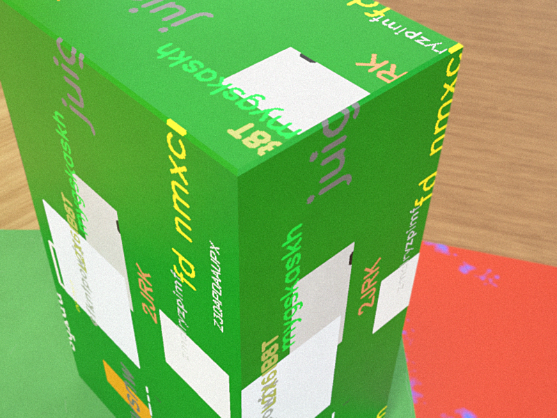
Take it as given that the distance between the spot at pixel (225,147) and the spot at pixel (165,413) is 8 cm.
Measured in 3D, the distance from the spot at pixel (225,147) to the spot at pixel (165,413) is 8 cm.
